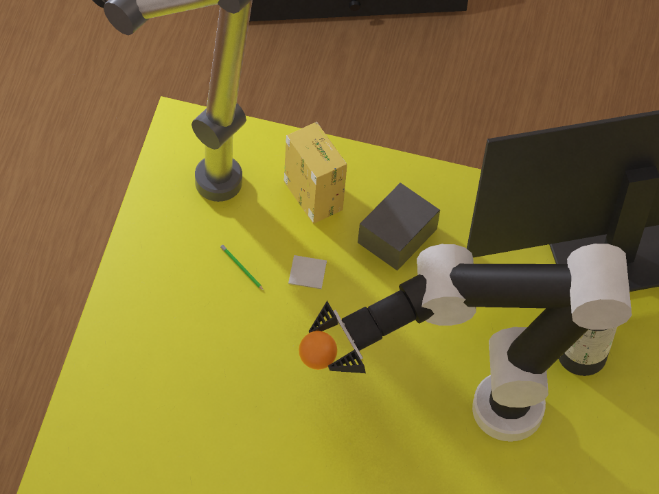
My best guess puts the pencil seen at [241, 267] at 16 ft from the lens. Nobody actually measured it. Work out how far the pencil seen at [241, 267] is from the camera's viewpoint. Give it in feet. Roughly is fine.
about 13 ft
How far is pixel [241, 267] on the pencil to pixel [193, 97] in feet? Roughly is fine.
about 4 ft
